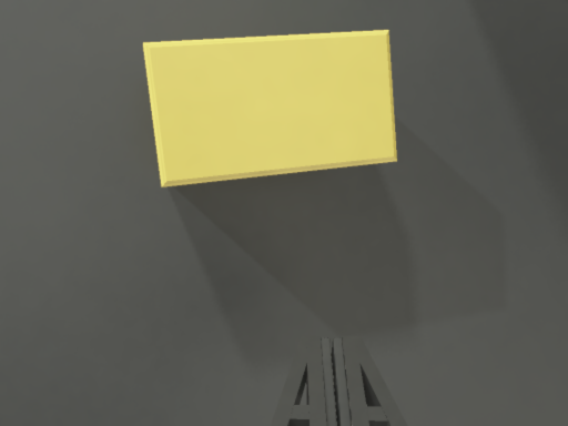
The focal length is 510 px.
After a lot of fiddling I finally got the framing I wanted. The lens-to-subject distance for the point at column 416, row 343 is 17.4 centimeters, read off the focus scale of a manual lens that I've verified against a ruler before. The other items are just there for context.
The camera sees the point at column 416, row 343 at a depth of 17.4 centimeters.
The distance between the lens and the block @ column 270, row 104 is 11.2 centimeters.
